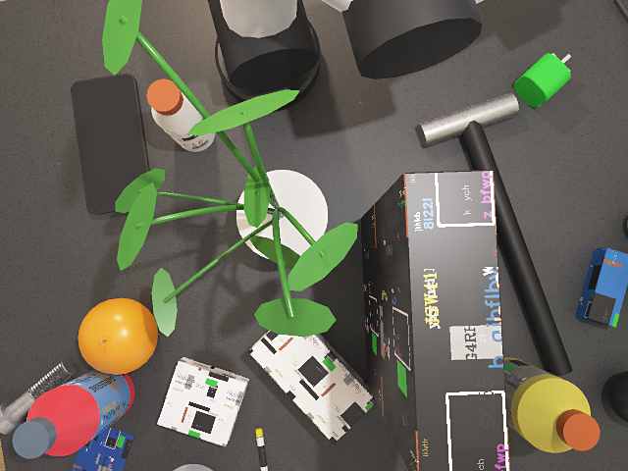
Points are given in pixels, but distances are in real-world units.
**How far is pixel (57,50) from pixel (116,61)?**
45 cm.

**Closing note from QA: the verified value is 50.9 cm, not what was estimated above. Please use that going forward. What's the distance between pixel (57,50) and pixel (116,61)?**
50.9 cm.

